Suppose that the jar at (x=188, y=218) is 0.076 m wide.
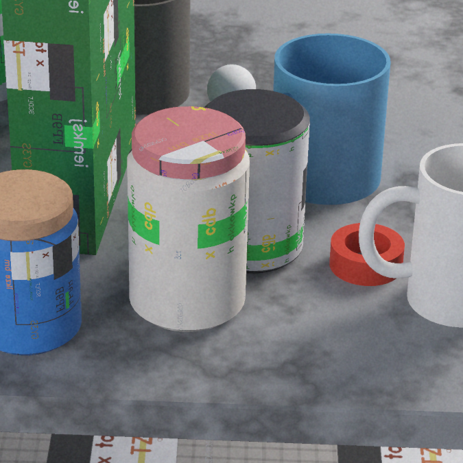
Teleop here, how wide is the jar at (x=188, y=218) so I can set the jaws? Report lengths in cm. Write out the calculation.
Actual size = 7.6 cm (as stated)
So the width is 7.6 cm.
